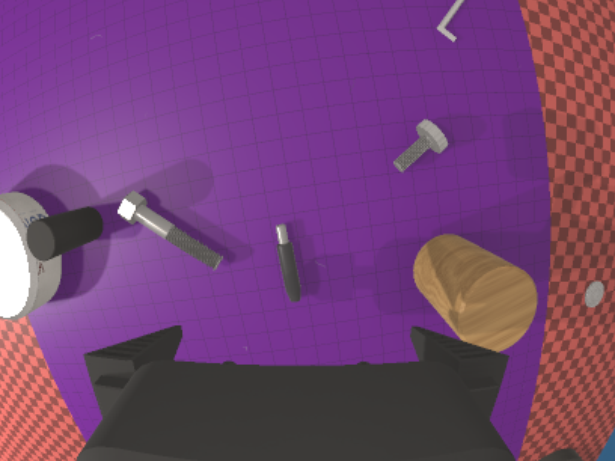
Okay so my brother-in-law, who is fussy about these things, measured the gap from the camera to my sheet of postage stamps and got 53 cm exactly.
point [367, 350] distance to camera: 21.5 cm
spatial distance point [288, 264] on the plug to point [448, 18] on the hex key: 17.3 cm
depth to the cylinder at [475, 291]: 13.4 cm
